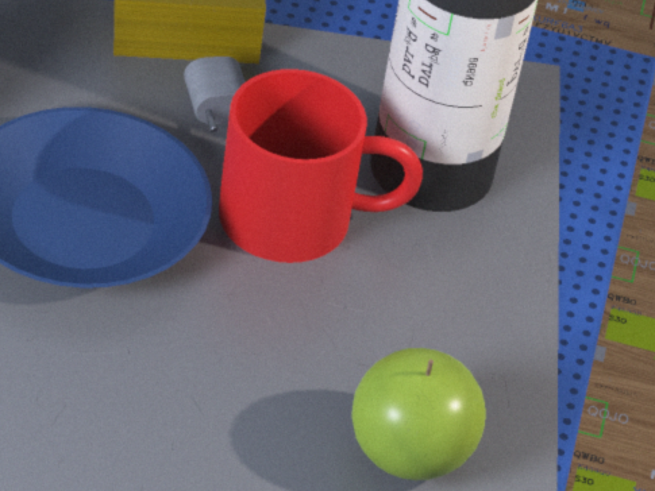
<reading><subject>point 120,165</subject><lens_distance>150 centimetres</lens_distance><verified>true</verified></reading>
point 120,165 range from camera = 150 centimetres.
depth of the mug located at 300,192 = 141.8 centimetres.
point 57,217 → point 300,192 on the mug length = 17 centimetres.
